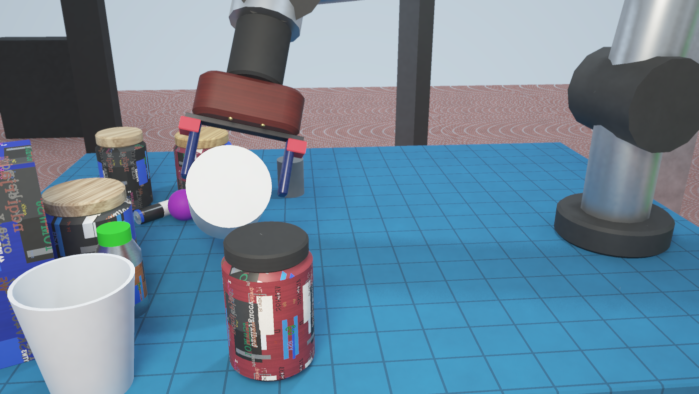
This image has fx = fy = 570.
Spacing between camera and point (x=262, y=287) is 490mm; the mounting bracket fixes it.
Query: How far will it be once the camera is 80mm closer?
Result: That would be 410mm.
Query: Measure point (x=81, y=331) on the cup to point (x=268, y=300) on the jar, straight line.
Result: It comes to 152mm.
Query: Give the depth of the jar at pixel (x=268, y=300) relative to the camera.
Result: It's 495mm away.
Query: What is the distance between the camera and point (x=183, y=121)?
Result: That's 671mm.
